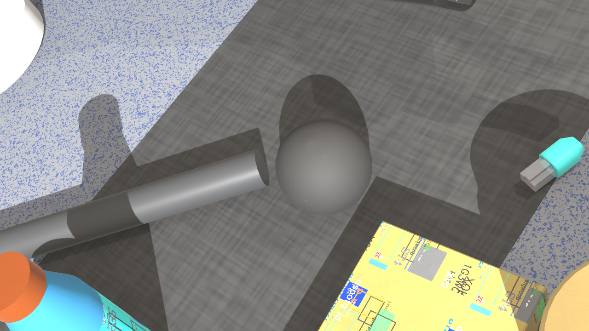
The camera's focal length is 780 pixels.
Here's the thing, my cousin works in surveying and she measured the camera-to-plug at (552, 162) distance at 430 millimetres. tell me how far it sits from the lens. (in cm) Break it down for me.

Distance = 43.0 cm (your figure)
No estimate is needed, so the answer is 43.0 cm.
